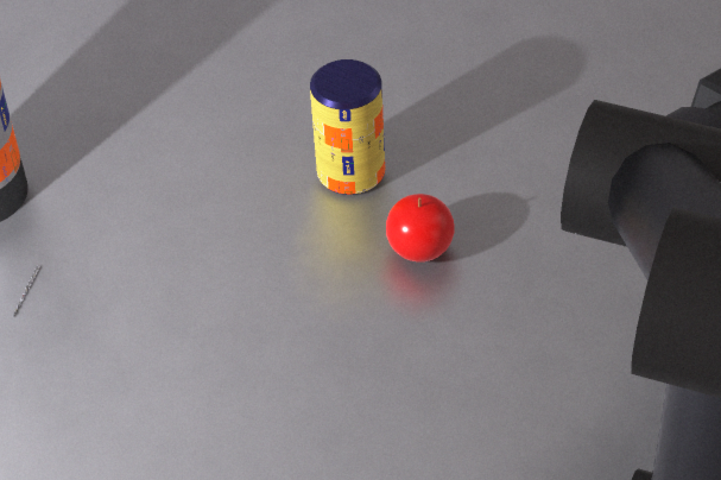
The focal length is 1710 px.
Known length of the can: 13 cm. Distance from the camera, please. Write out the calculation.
Actual size ≈ 13.0 cm (as stated)
Edge pixels: (344, 59), (350, 193)
Size in pixels = √((350 − 344)² + (193 − 59)²) = 134 px
Depth = focal length × actual size / size in pixels = 1710 × 13.0 / 134 = 165.9 cm
